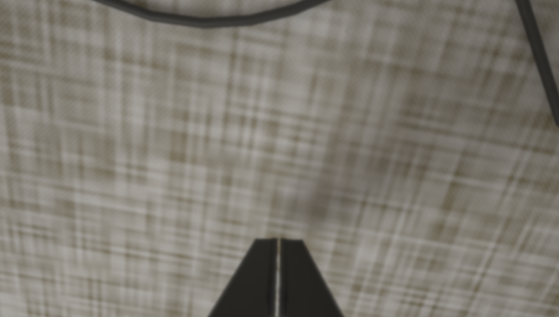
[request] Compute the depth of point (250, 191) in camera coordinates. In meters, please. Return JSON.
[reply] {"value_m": 0.127}
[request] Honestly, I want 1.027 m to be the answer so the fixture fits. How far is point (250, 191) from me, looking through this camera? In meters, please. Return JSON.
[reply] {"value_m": 0.127}
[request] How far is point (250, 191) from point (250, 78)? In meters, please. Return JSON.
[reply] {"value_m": 0.042}
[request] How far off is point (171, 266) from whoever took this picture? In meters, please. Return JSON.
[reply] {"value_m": 0.14}
